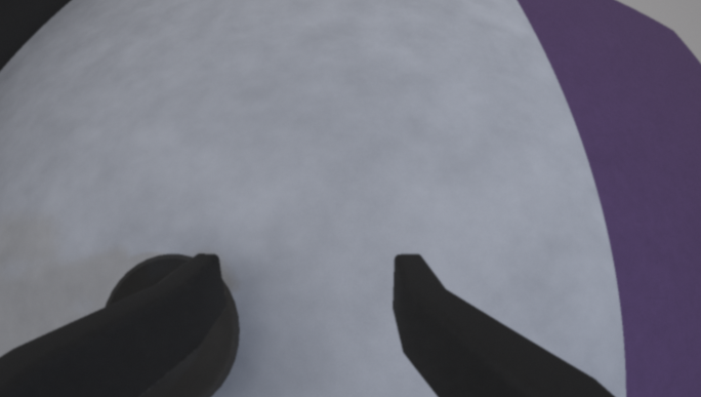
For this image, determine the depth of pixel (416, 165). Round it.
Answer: 26 centimetres
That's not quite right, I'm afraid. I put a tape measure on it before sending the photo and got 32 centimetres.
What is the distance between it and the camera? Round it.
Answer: 32 centimetres
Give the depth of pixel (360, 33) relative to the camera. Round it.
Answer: 44 centimetres
